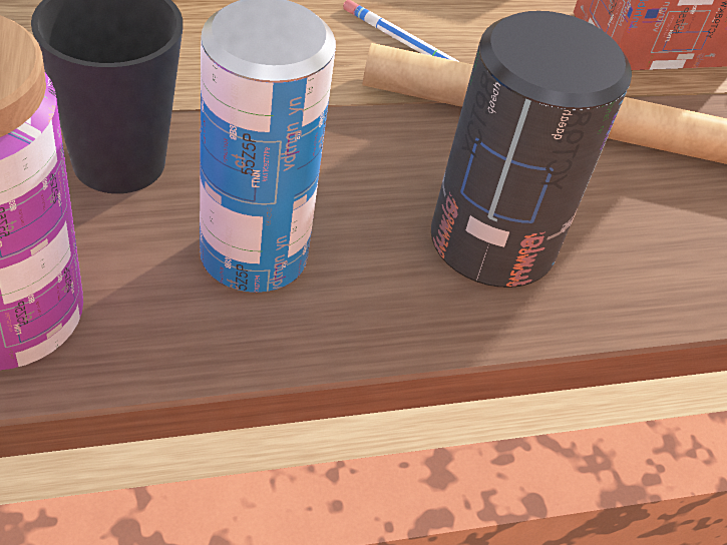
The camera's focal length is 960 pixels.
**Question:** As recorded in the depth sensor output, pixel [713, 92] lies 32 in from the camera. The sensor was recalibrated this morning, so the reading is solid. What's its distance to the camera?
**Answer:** 32 in

